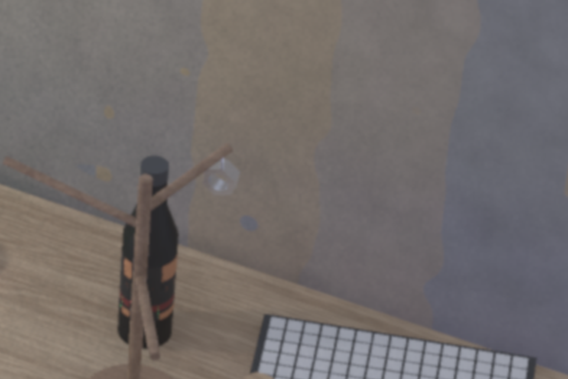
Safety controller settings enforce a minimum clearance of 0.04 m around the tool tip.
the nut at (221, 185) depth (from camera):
2.83 m
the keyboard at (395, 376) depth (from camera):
2.97 m
